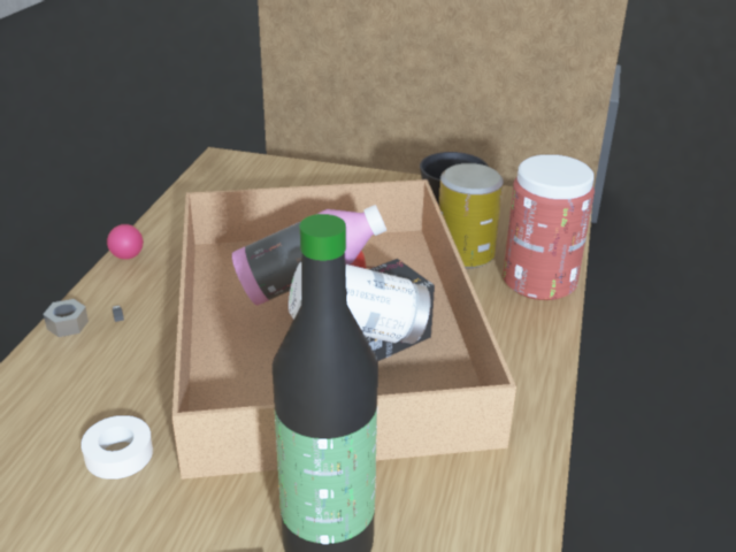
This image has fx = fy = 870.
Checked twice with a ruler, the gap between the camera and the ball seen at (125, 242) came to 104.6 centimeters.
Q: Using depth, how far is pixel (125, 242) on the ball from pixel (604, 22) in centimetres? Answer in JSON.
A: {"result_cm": 81.3}
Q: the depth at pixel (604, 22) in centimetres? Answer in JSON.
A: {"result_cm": 135.8}
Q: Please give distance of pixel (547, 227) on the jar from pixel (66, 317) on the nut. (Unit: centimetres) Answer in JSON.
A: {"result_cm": 53.3}
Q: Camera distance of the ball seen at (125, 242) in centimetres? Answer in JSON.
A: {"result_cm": 104.6}
